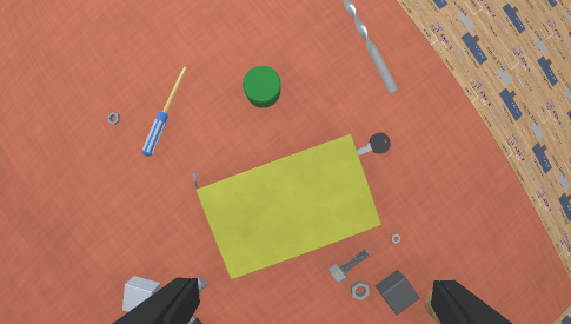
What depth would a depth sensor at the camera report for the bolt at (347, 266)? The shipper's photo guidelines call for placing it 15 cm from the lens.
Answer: Looks like 40.8 cm.
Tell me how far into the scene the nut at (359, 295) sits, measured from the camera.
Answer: Estimated at 41.7 cm.
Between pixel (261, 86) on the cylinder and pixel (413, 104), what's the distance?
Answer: Roughly 17.5 cm in a straight line.
